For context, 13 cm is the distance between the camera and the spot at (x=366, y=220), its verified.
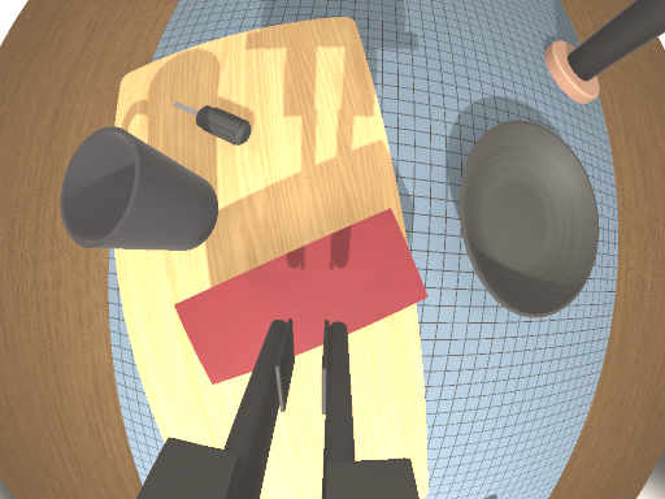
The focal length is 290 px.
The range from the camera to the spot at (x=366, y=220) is 13 cm.
